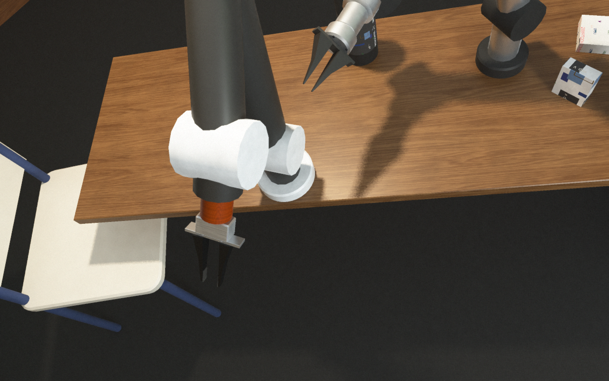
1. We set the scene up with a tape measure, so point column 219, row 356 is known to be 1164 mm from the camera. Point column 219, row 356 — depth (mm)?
1164 mm
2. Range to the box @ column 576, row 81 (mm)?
~719 mm
